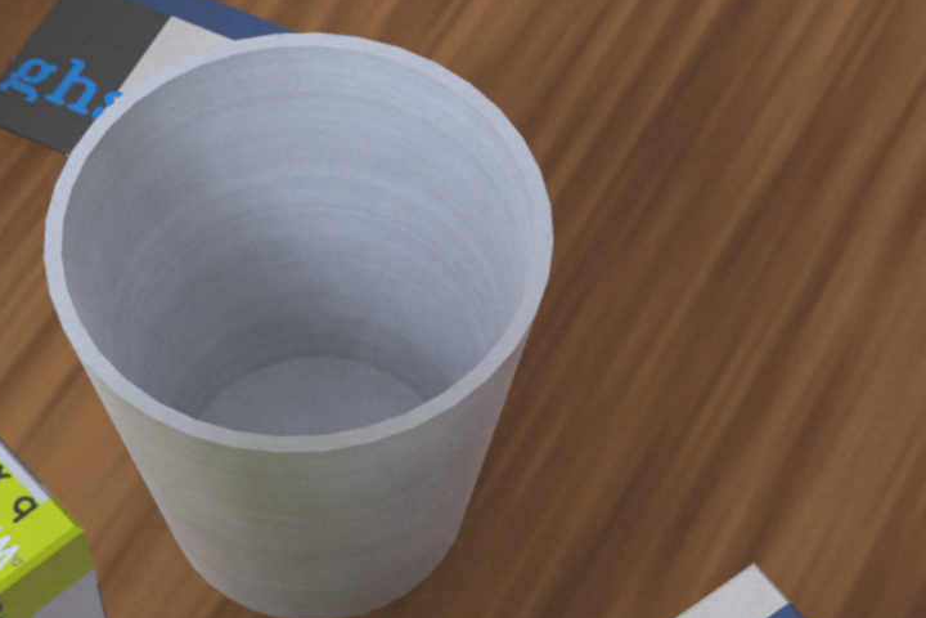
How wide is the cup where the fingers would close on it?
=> 8.6 cm
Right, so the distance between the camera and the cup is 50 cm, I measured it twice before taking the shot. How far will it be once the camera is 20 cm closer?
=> 30 cm
